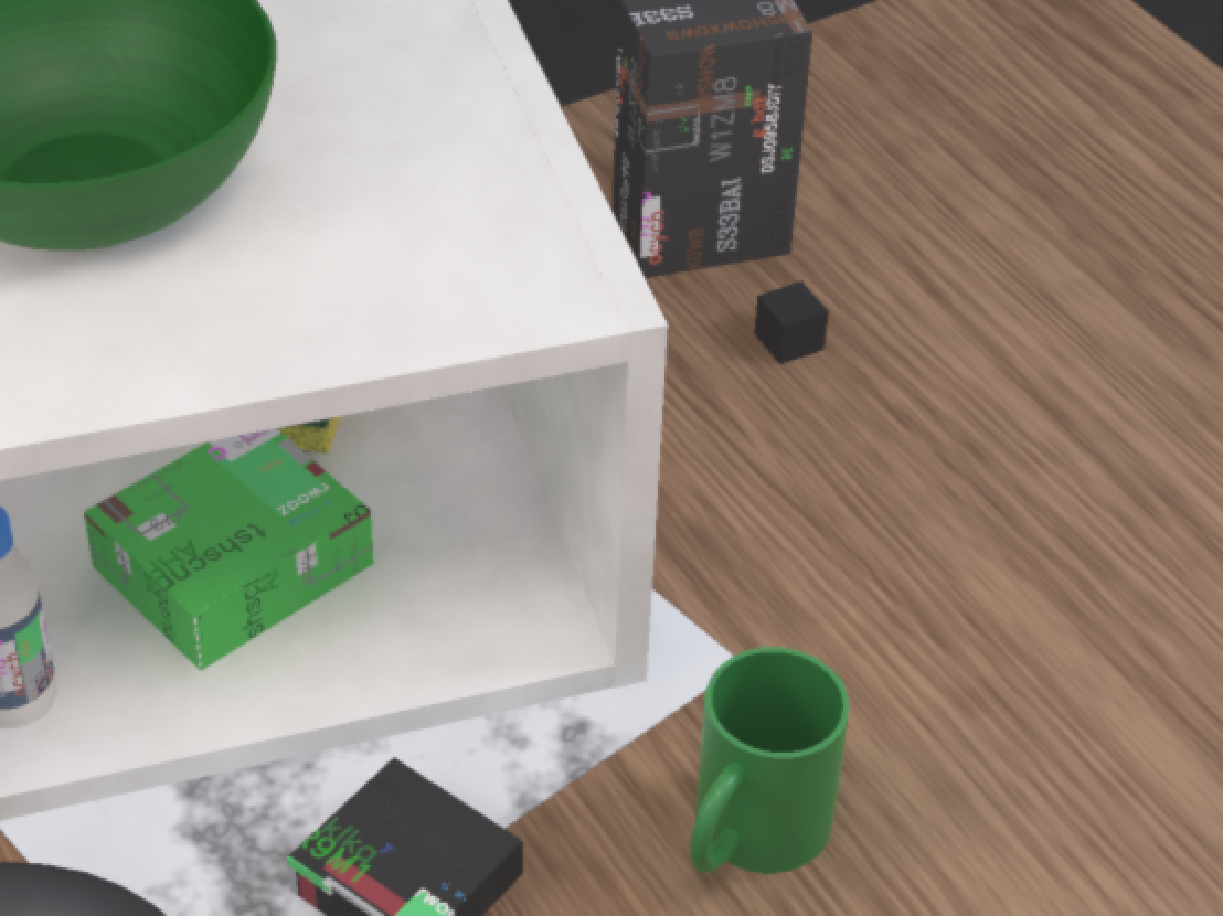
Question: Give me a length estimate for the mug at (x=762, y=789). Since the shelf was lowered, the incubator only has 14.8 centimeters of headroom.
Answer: 11 centimeters

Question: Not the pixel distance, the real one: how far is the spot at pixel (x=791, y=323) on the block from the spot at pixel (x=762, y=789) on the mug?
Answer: 37.2 centimeters

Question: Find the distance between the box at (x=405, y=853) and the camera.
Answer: 116.7 centimeters

